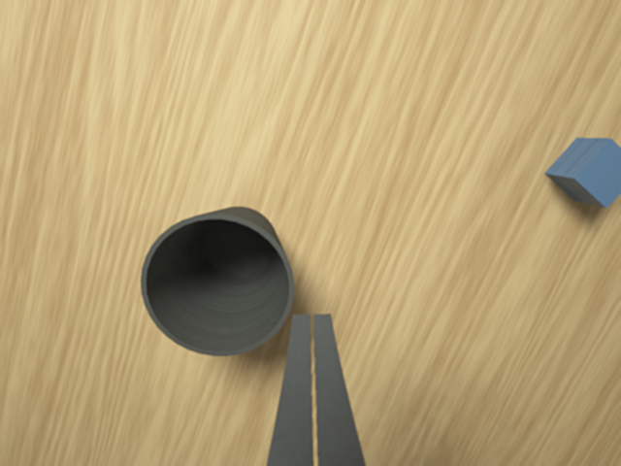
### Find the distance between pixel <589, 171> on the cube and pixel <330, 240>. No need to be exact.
Approximately 19 centimetres.

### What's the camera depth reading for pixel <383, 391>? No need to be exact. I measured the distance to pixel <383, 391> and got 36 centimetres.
36 centimetres.

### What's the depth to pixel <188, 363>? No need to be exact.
Approximately 34 centimetres.

